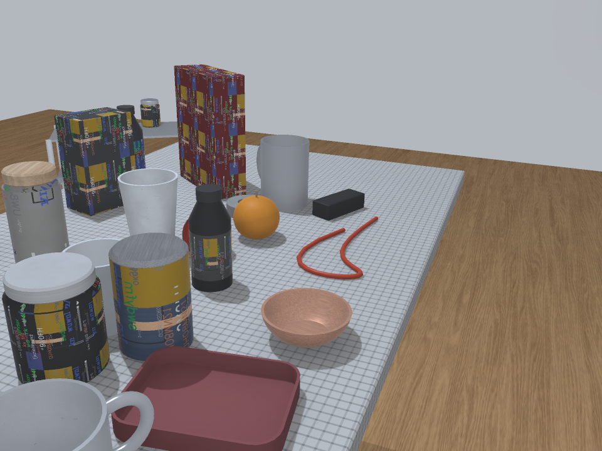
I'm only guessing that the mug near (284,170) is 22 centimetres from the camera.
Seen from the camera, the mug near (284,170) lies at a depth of 92 centimetres.
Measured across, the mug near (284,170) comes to 8.2 centimetres.
